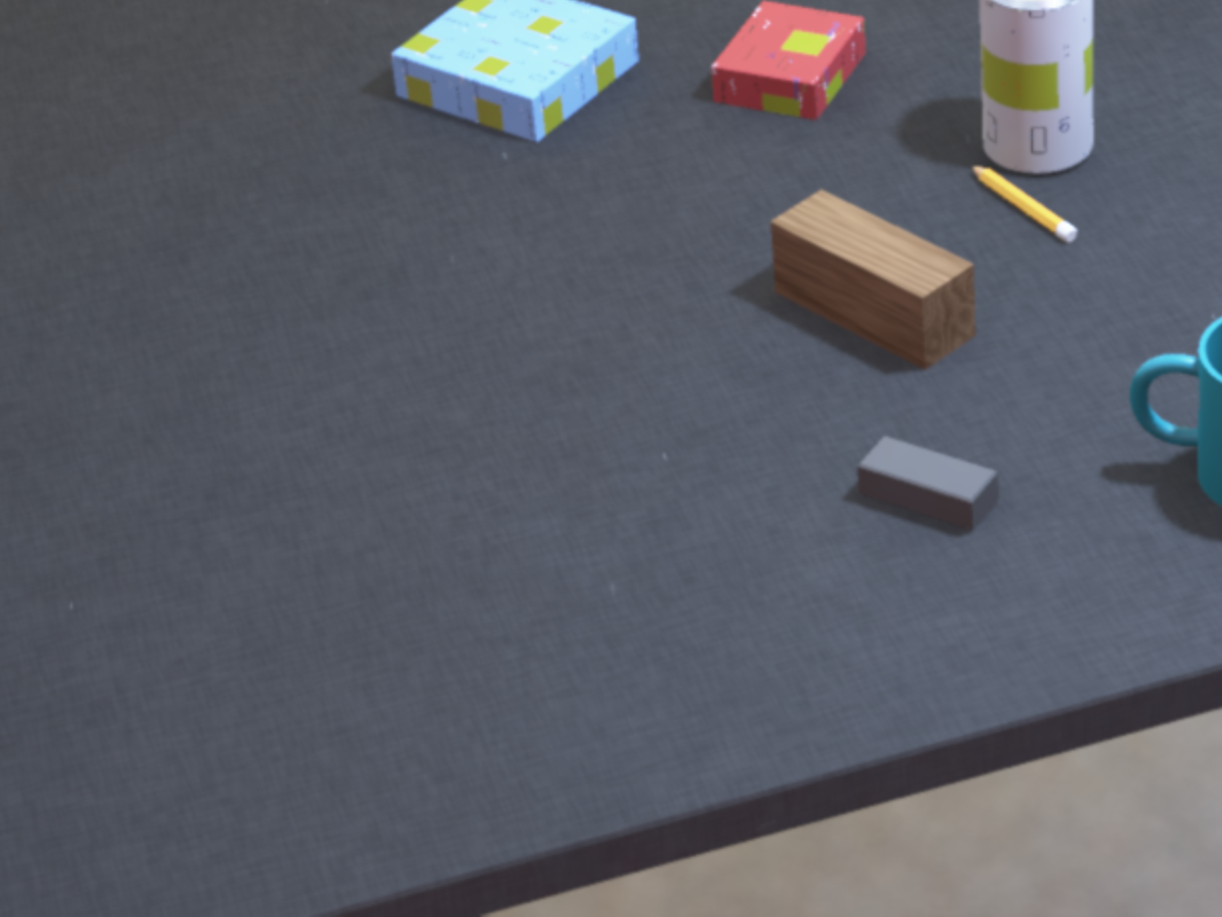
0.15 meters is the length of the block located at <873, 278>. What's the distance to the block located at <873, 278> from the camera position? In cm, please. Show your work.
Real size = 15.0 cm (given)
Endpoints: (772, 228), (973, 328)
Size in pixels = sqrt((973 - 772)^2 + (328 - 228)^2) = 225 px
Focal length: about 3650 px
Depth = focal length * real size / size in pixels = 3650 * 15.0 / 225 = 243.3 cm
